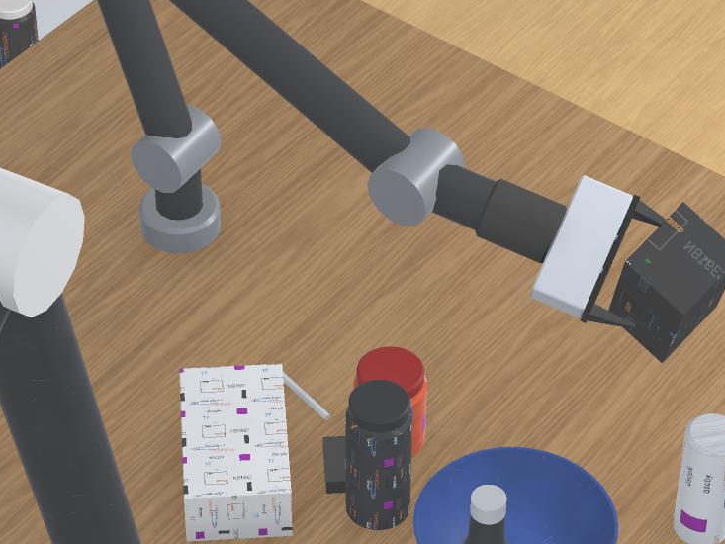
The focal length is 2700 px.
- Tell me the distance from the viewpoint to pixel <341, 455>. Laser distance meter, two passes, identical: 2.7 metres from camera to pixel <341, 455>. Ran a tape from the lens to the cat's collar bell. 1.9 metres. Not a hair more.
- 2.7 metres
